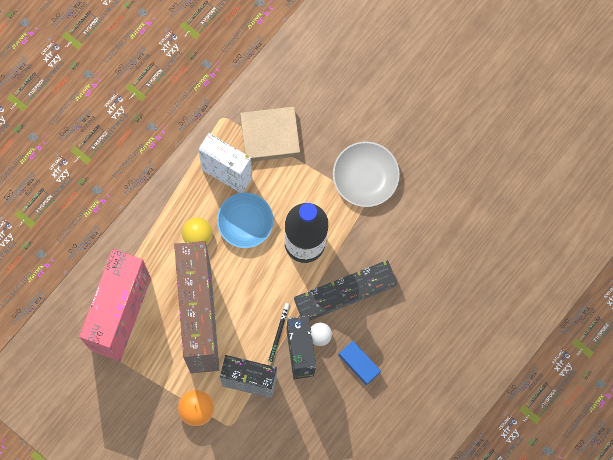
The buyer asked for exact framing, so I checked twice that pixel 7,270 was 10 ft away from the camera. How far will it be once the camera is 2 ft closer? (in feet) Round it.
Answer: Going by the figure you gave, it's 8 ft.
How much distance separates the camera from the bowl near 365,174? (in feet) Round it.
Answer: 8 ft from the camera.
